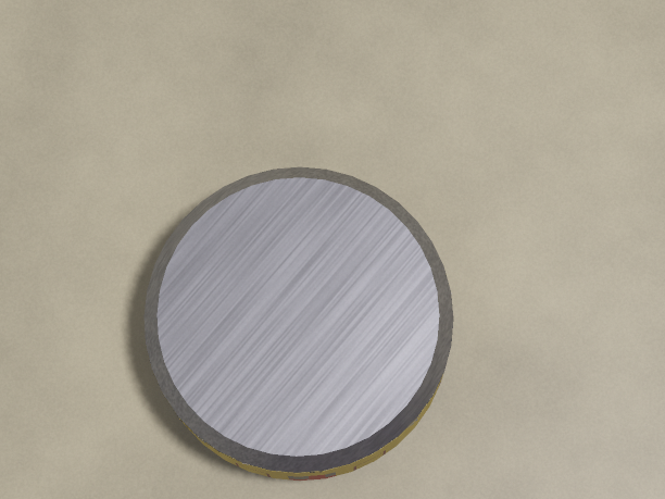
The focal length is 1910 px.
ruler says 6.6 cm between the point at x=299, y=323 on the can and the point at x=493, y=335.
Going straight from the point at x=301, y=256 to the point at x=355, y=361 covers 3.3 cm.
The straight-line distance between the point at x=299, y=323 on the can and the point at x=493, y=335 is 6.6 cm.
